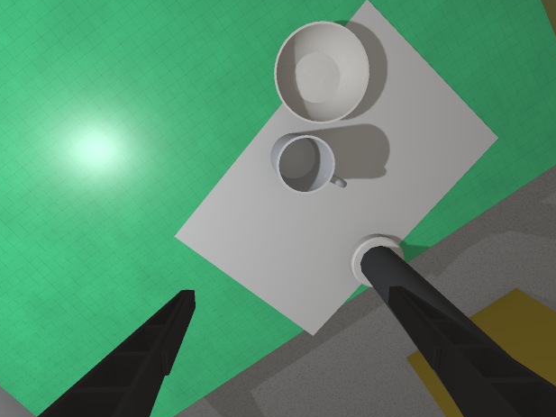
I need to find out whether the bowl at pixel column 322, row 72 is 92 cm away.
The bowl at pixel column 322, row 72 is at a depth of 48 cm.
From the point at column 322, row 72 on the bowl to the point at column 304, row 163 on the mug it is 13 cm.
